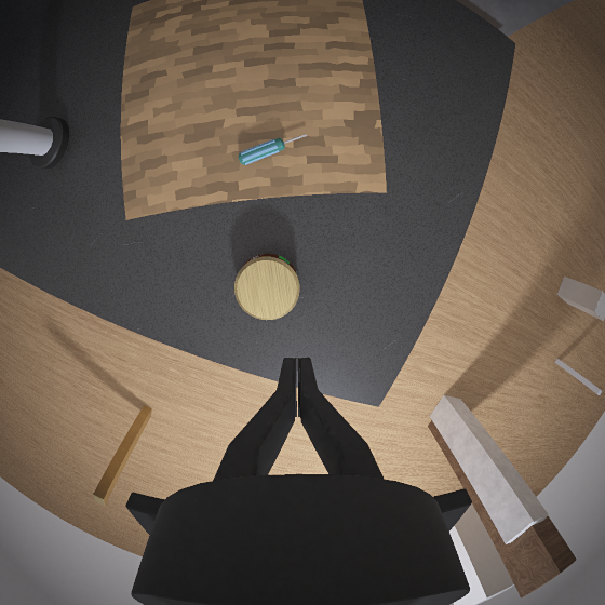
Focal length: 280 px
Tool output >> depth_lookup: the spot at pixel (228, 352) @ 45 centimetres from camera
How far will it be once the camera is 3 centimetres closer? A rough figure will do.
42 centimetres
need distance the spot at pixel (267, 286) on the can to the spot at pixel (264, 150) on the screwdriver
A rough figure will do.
19 centimetres
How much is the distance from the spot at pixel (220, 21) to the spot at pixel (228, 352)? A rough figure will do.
55 centimetres
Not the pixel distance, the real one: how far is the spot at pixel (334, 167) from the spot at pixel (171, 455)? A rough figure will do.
203 centimetres
